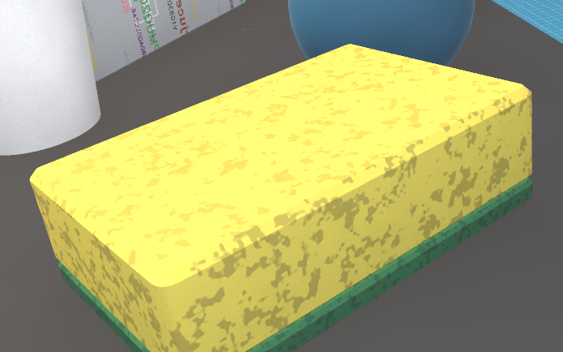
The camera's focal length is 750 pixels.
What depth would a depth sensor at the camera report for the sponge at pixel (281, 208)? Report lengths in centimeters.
15
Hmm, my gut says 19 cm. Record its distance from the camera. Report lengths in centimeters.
15
